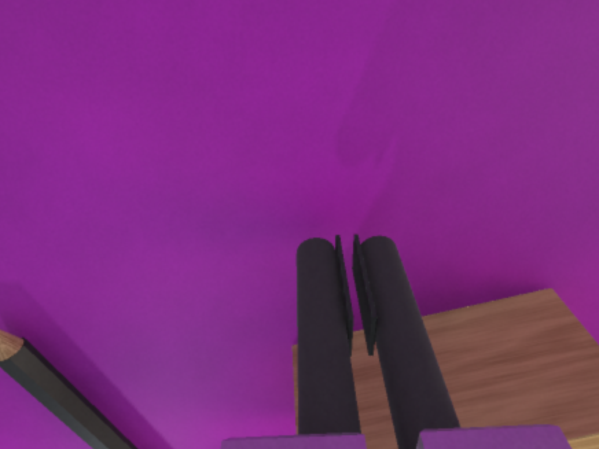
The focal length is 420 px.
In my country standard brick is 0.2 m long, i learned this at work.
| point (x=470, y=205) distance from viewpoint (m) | 0.12 |
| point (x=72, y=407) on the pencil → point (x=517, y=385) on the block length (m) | 0.15 |
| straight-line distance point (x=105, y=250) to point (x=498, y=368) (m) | 0.12 |
